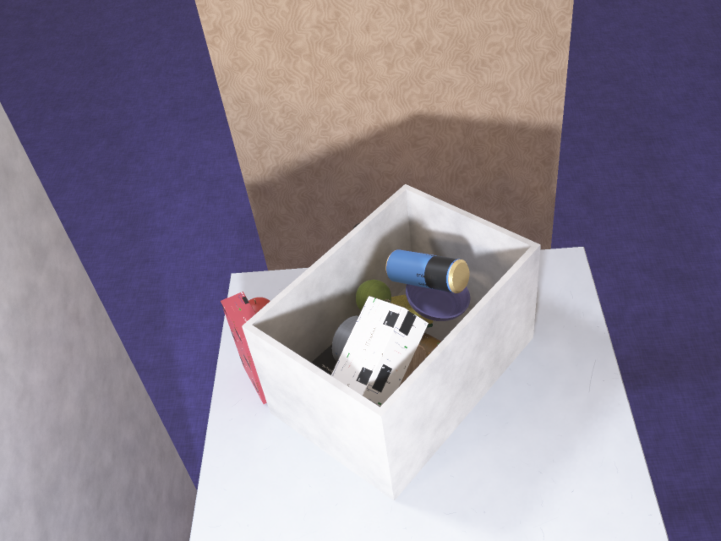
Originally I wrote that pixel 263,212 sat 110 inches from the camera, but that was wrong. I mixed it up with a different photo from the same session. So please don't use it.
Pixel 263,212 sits 72 inches from the camera.
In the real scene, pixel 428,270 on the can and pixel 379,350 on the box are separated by 8 inches, point to point.
